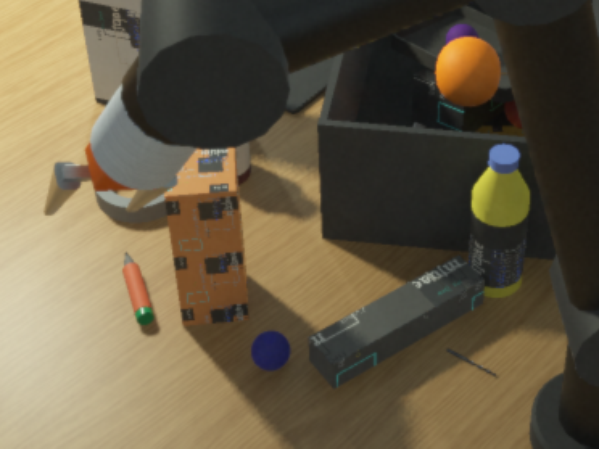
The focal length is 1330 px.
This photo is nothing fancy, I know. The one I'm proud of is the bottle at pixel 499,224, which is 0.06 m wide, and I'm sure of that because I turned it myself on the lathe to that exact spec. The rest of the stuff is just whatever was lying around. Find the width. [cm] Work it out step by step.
Real span = 6.0 cm (from the question)
So the width is 6.0 cm.
